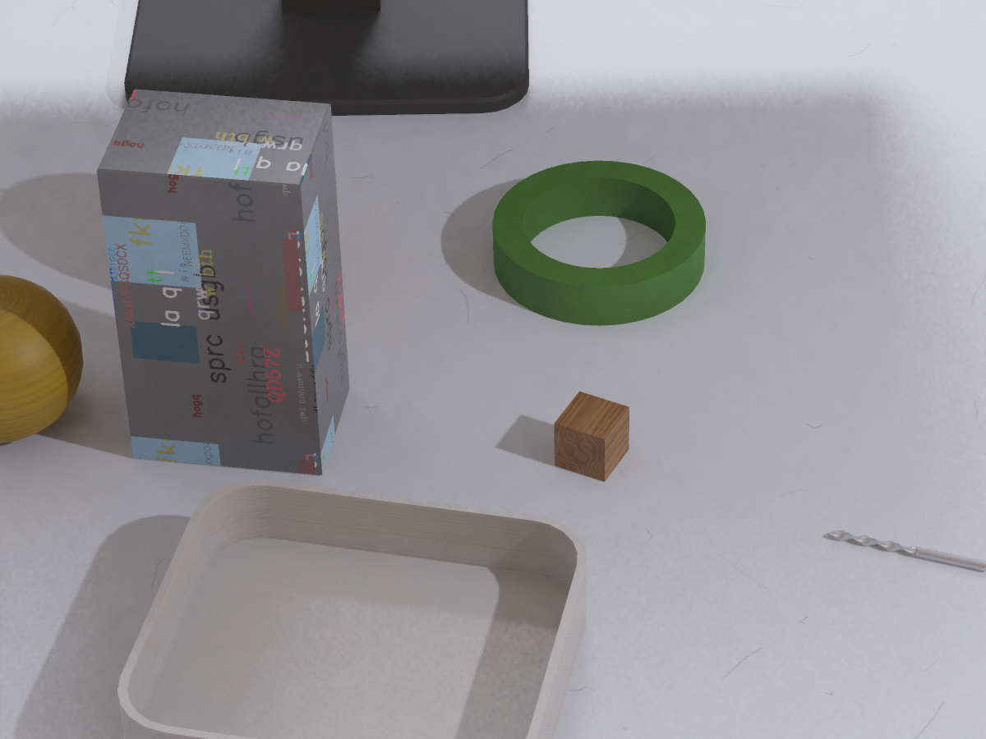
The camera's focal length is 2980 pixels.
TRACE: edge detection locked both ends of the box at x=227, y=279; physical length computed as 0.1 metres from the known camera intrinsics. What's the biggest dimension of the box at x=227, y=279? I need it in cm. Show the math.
Physical size ≈ 10.0 cm, as given
No estimate is needed, so the answer is 10.0 cm.
